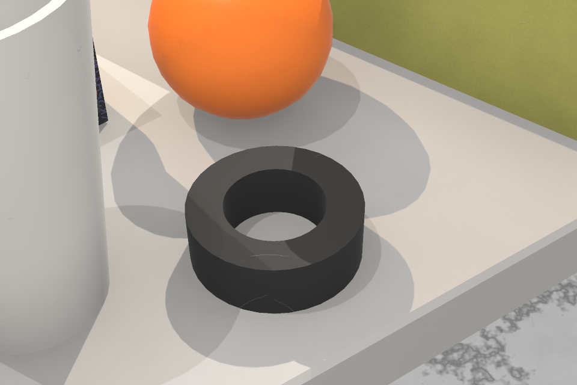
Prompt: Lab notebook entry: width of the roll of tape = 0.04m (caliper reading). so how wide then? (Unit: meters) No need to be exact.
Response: 0.04m.

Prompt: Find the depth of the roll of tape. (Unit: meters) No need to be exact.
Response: 0.2m.

